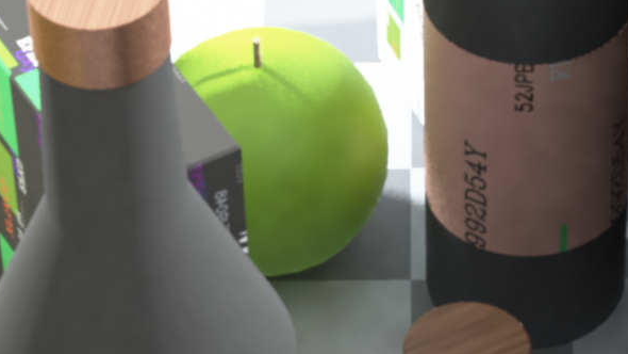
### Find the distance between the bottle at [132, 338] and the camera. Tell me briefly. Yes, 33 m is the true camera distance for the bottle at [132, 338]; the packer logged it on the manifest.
About 33 inches, going by the photo. Is 33 m a typo?

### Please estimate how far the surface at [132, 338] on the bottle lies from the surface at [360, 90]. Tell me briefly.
About 11.7 inches apart.

